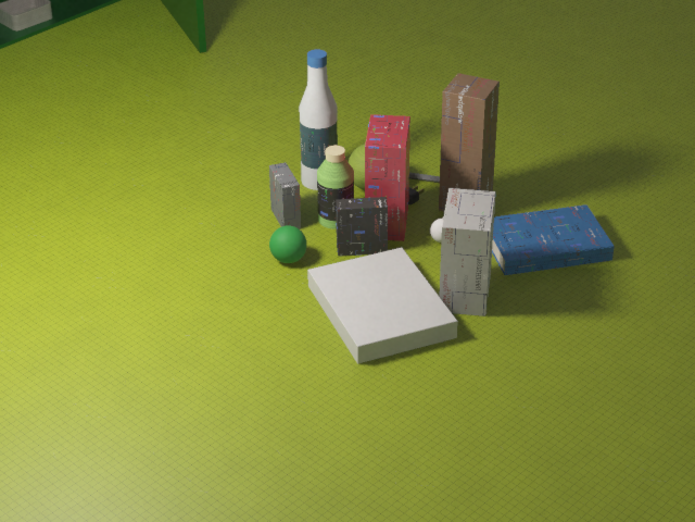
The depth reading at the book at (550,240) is 2.14 meters.
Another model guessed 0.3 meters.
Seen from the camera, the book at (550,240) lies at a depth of 2.14 meters.
